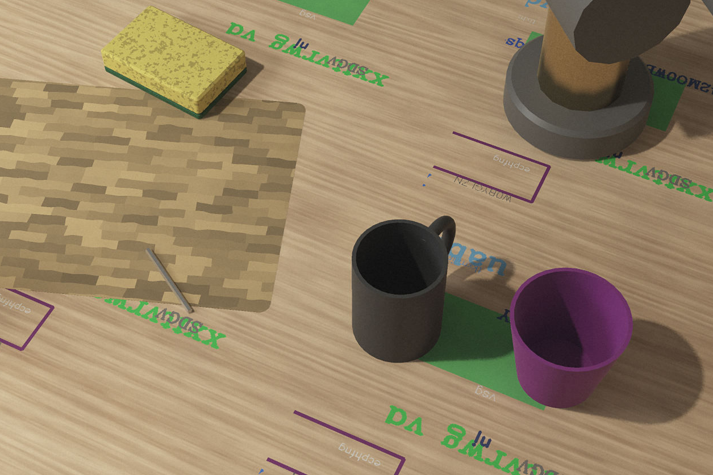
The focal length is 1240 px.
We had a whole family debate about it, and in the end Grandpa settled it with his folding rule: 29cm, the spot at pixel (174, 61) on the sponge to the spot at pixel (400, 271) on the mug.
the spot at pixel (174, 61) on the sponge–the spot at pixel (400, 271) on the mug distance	29cm
